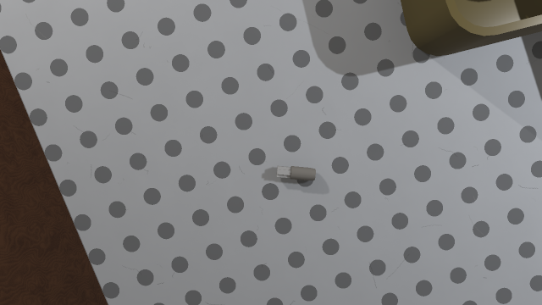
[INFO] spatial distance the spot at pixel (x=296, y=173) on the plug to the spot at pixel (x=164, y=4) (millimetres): 232
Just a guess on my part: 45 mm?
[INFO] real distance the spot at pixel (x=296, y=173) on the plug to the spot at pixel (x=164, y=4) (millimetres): 232
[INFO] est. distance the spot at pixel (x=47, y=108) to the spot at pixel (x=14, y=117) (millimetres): 484
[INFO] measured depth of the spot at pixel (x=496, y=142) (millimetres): 400
